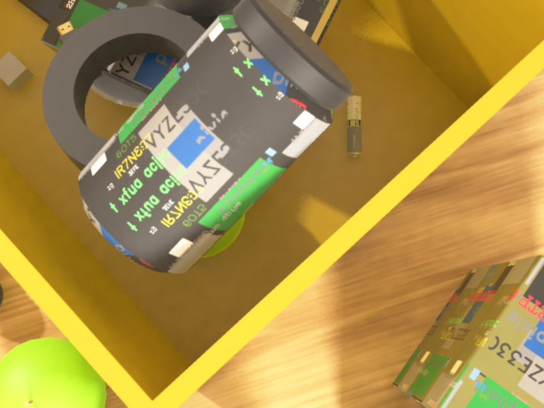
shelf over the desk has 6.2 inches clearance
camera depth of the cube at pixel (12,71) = 25 inches.
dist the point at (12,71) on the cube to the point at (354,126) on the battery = 10 inches.
